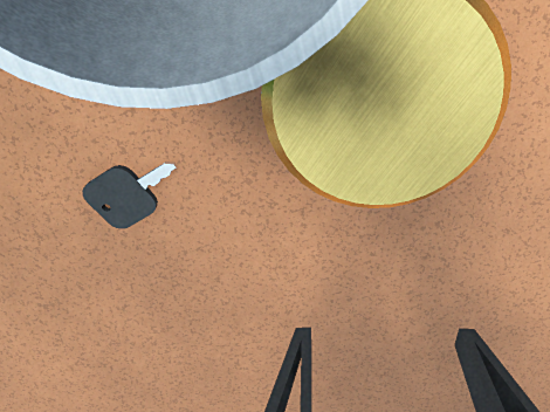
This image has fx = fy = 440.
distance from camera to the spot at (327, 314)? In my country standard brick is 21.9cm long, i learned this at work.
24.4cm
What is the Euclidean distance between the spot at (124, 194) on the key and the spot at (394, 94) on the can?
12.9cm
